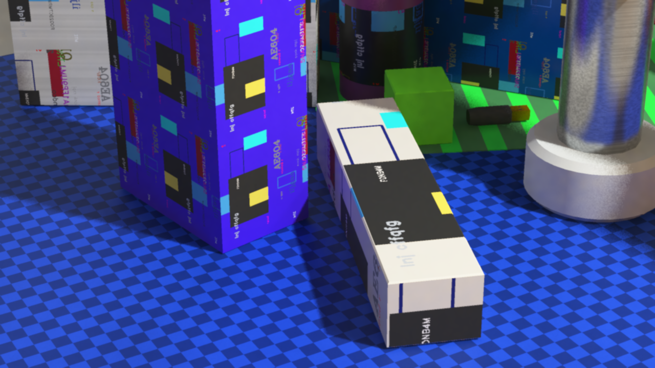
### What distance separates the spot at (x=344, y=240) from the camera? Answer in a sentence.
The camera sees the spot at (x=344, y=240) at a depth of 29.3 in.

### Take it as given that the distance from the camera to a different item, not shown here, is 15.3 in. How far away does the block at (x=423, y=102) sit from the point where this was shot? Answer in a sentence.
The block at (x=423, y=102) is at a depth of 32.5 in.

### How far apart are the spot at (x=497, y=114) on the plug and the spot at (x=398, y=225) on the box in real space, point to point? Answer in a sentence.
The segment joining the spot at (x=497, y=114) on the plug and the spot at (x=398, y=225) on the box has a length of 7.8 in.

